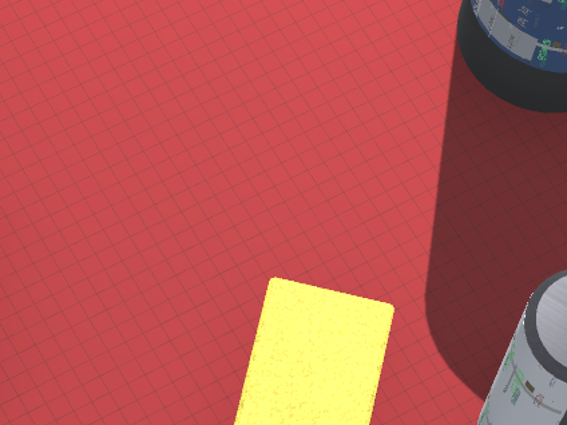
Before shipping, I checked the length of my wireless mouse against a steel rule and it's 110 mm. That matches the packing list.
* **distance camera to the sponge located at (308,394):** 1043 mm.
